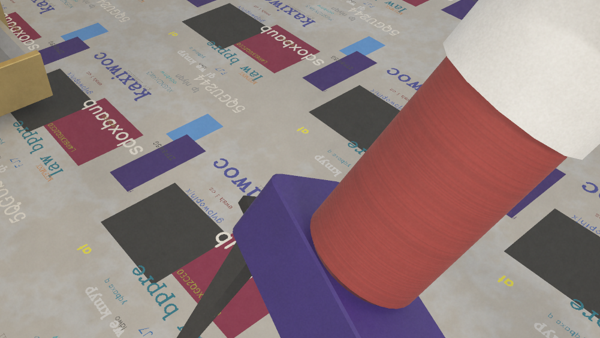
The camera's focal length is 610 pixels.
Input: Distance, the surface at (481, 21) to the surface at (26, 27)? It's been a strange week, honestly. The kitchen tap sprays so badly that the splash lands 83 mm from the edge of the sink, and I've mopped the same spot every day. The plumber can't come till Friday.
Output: 982 mm
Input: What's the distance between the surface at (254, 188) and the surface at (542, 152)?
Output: 578 mm
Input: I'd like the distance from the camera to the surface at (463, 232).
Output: 191 mm
